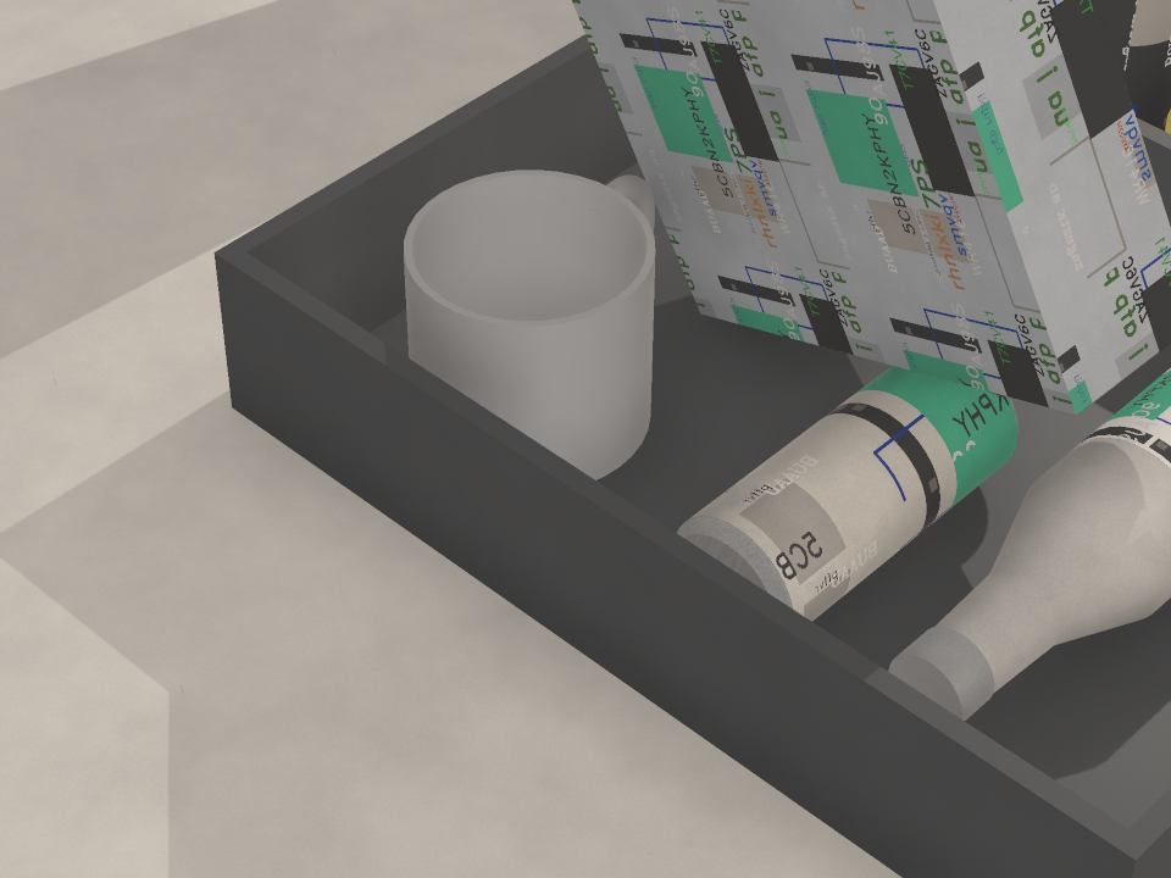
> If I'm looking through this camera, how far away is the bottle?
The bottle has a depth from the camera of 873 millimetres.
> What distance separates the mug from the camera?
The mug is at a depth of 1008 millimetres.
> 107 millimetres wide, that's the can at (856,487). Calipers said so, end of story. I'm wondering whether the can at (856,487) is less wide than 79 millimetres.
No.
